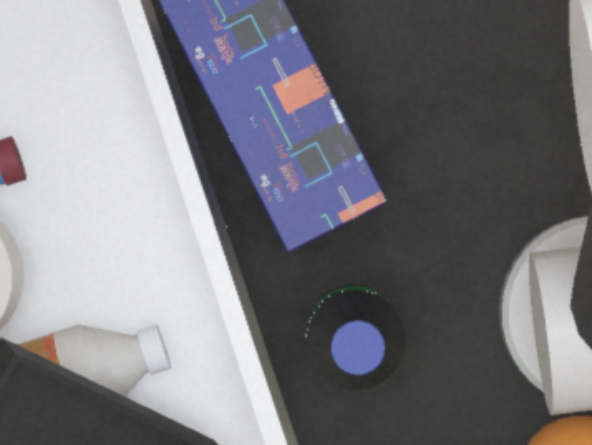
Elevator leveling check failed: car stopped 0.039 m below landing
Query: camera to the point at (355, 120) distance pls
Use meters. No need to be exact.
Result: 1.7 m
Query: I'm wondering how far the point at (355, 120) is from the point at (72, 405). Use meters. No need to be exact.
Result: 0.3 m
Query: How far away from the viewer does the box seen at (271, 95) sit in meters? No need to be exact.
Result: 1.4 m
